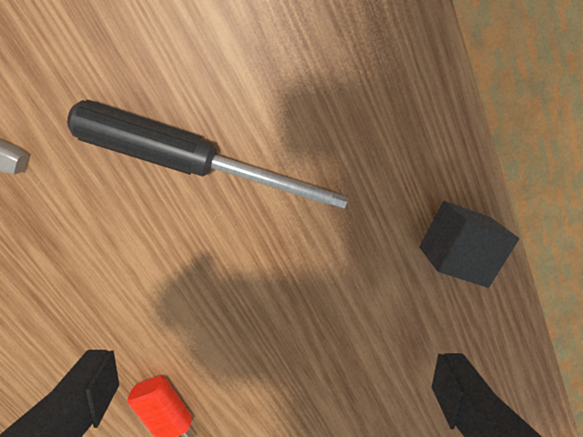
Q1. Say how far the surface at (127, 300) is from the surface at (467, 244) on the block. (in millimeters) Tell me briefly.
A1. 219mm

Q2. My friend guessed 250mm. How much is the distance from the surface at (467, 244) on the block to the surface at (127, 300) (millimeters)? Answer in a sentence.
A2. That's roughly 219mm.

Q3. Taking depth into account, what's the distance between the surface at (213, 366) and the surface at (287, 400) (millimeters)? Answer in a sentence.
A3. They're about 65mm apart.

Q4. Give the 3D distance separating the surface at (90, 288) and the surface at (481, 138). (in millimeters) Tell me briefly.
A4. Just about 266mm.

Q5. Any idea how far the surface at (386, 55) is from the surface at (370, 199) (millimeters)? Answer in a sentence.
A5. They're about 83mm apart.

